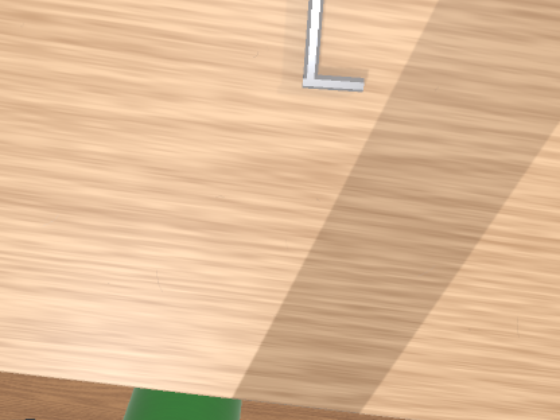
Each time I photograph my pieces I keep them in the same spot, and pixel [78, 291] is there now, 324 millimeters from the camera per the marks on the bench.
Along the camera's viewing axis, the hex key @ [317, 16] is 273 millimeters out.
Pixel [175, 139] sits 297 millimeters from the camera.
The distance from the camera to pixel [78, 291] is 324 millimeters.
